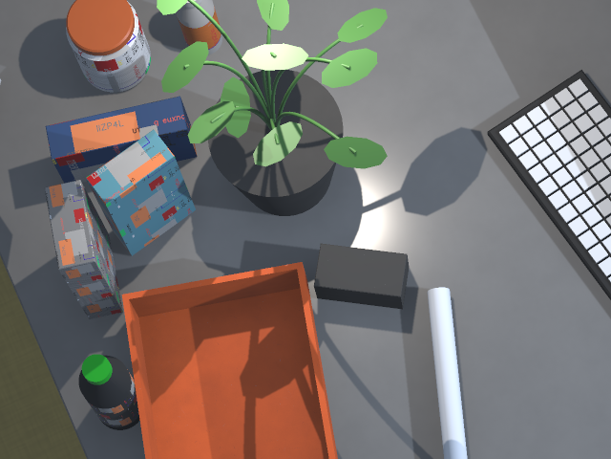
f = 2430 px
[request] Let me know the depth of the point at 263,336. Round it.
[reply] About 2.7 metres.
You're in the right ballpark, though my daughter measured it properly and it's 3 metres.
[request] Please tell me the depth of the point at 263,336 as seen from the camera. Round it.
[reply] 3 metres.
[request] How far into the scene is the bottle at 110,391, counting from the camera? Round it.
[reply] About 2.8 metres.
